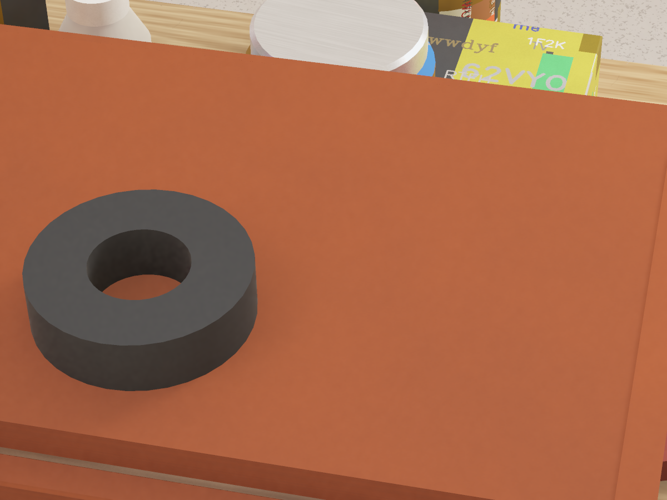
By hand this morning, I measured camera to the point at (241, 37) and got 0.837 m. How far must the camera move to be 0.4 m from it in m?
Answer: 0.437 m
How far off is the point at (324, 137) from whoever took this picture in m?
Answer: 0.522 m
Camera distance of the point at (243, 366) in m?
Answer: 0.458 m
